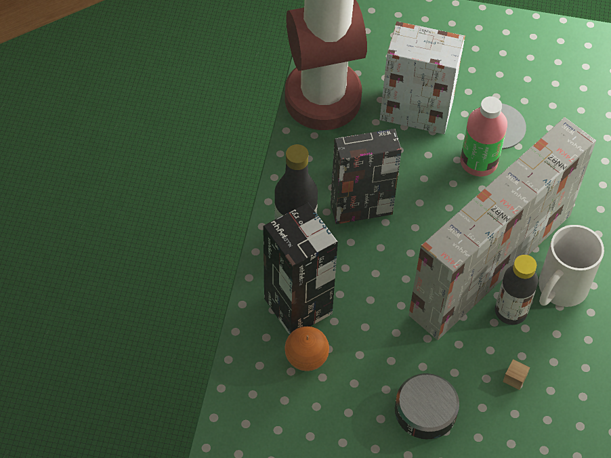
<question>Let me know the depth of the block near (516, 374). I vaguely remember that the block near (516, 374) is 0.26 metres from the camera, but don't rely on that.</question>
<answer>1.87 metres</answer>
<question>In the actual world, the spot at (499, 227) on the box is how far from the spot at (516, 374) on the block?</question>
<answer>0.22 metres</answer>
